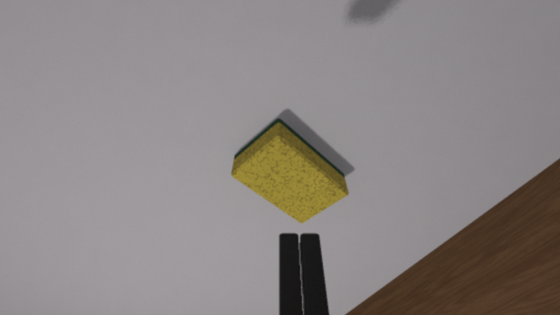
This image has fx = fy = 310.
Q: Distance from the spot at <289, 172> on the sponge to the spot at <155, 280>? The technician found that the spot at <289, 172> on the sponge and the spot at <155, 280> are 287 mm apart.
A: 287 mm
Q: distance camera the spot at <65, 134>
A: 274 mm
